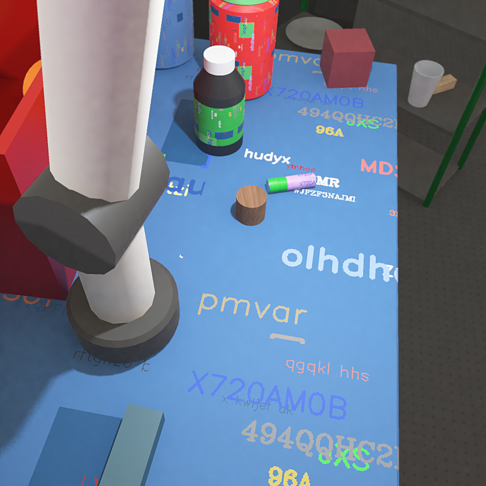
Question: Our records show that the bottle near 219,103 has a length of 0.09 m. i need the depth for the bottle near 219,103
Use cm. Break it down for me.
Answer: True size ≈ 9.0 cm (given)
Edge pixels: (219, 45), (219, 156)
Size in pixels = 156 − 45 = 111 px
Focal length ≈ 540 px
Distance from the camera = focal length × true size / size in pixels = 540 × 9.0 / 111 = 43.8 cm
